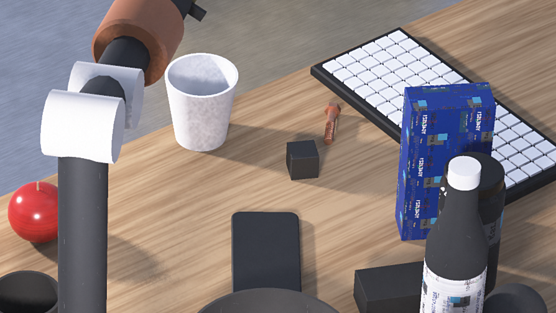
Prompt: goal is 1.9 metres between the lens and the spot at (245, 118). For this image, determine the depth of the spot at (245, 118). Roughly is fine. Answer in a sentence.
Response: The distance from the camera to the spot at (245, 118) is 2.8 metres.

